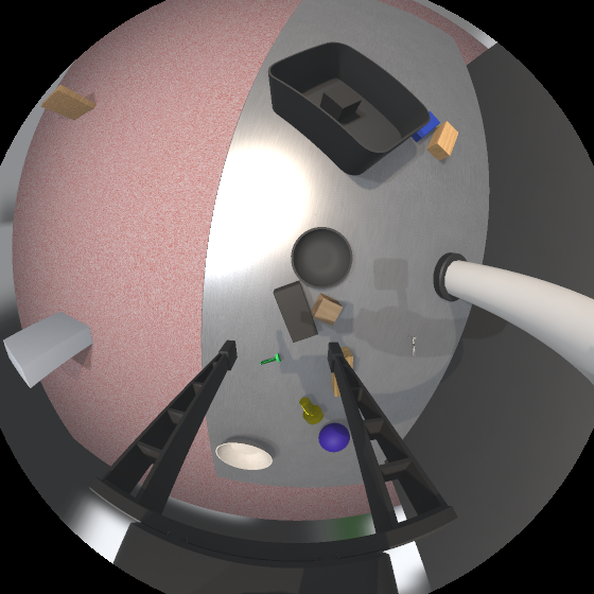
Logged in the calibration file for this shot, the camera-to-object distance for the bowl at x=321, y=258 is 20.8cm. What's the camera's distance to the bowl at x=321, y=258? 20.8cm
